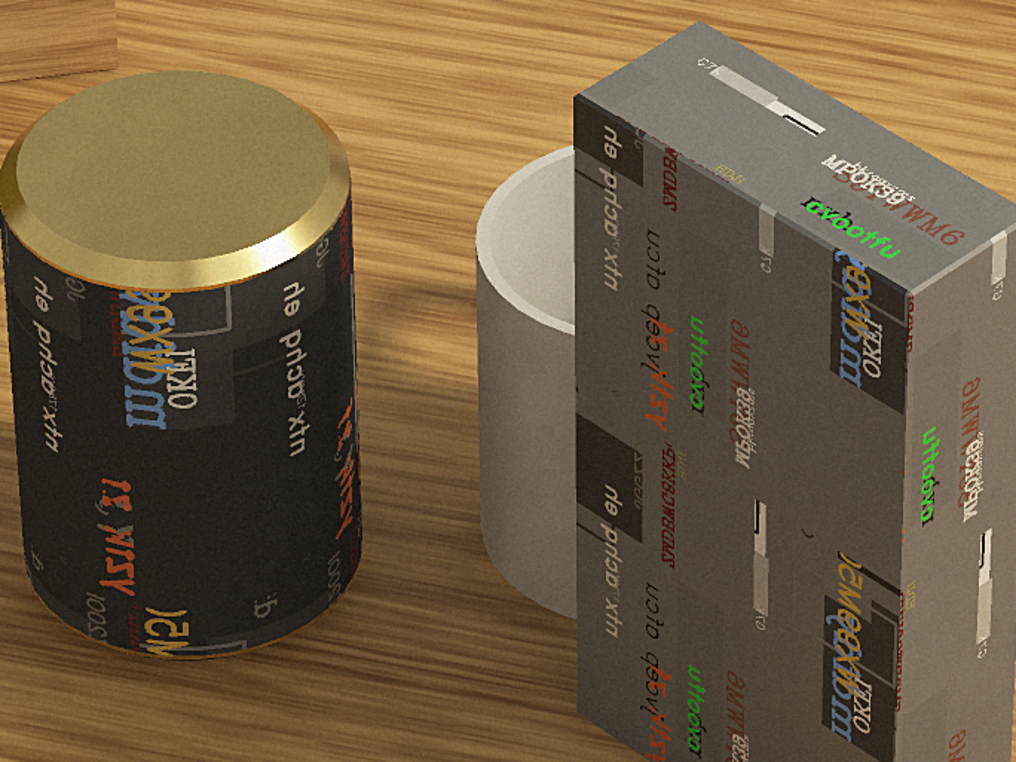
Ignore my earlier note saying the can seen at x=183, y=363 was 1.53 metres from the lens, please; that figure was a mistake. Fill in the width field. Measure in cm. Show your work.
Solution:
Depth ≈ 148.0 cm
Edge pixels: (12, 378), (356, 353)
Size in pixels = sqrt((356 - 12)^2 + (378 - 353)^2) = 345 px
Focal length ≈ 6970 px
Physical size = depth * size in pixels / focal length = 148.0 * 345 / 6970 = 7.3 cm
